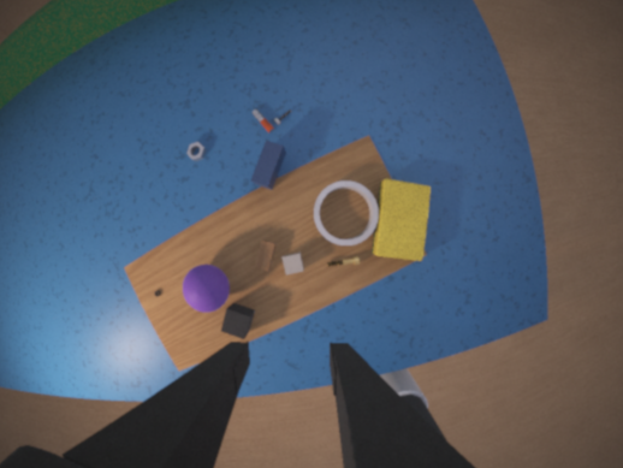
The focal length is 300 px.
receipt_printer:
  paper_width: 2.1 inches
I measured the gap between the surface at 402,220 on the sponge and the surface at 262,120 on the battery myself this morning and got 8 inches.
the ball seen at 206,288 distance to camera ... 11.8 inches
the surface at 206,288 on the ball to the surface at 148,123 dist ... 9.7 inches
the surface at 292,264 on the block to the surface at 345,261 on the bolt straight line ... 2.4 inches
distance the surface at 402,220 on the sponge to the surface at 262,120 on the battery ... 8 inches
